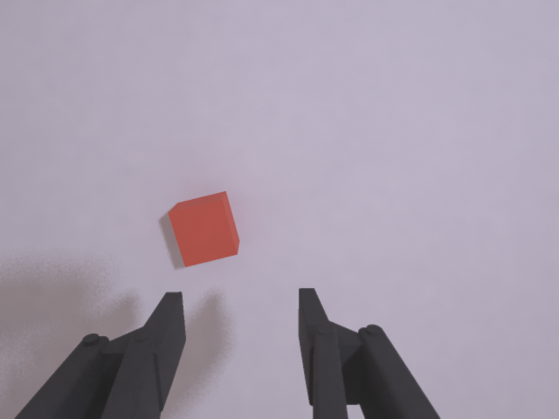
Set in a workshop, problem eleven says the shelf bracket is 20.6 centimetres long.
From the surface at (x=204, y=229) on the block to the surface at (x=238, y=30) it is 12.2 centimetres.
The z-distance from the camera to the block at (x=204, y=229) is 23.2 centimetres.
